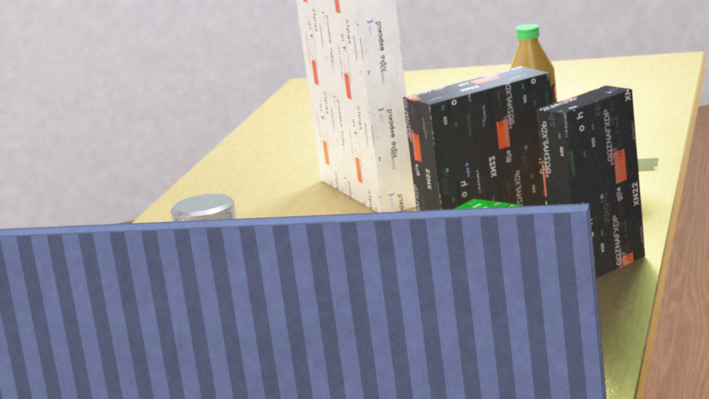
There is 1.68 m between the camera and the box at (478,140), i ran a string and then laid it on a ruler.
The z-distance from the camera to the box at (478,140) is 1.68 m.
